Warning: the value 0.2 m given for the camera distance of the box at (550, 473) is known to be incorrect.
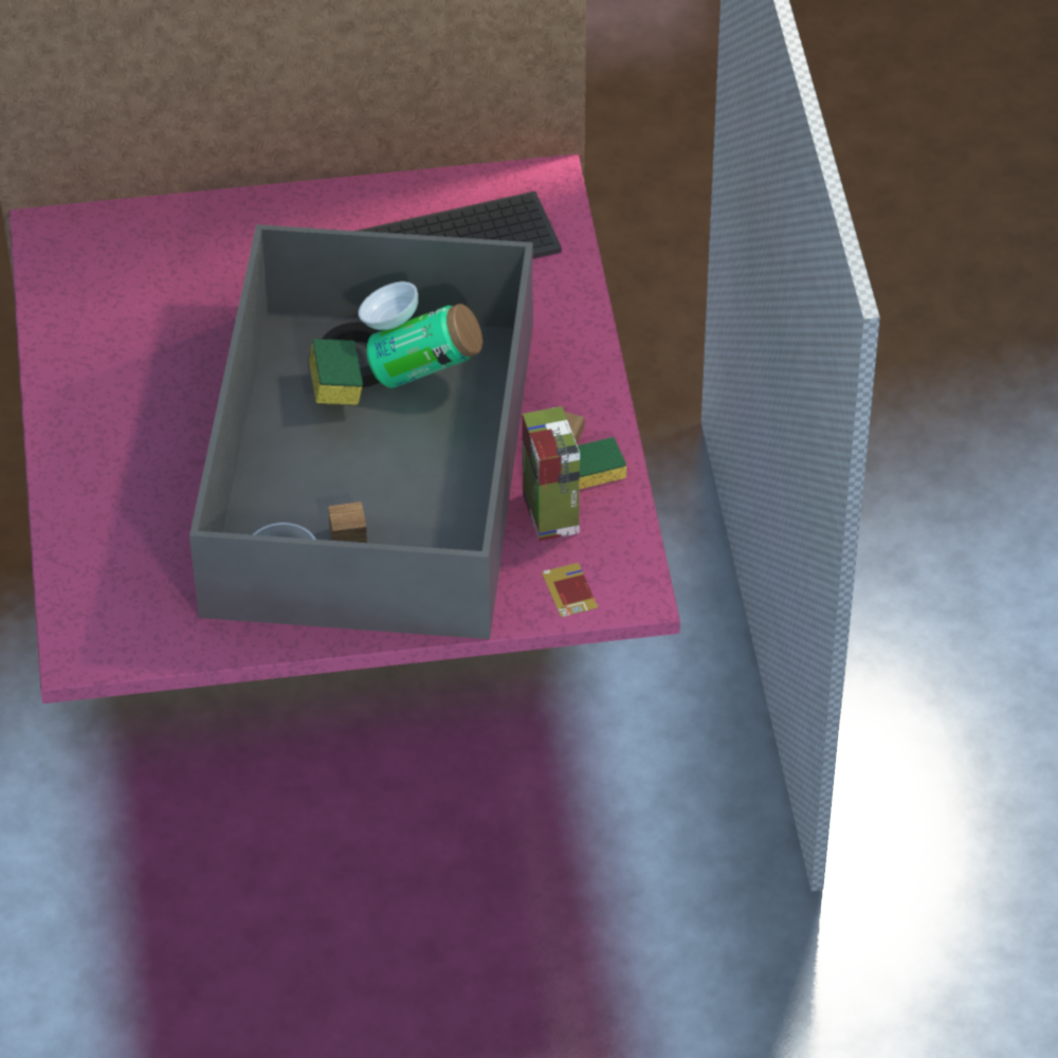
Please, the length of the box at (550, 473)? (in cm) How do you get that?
Depth ≈ 503.1 cm
Endpoints: (550, 409), (552, 538)
Size in pixels = √((552 - 550)² + (538 - 409)²) = 129 px
Focal length ≈ 3650 px
Actual size = depth · size in pixels / focal length = 503.1 · 129 / 3650 = 17.8 cm
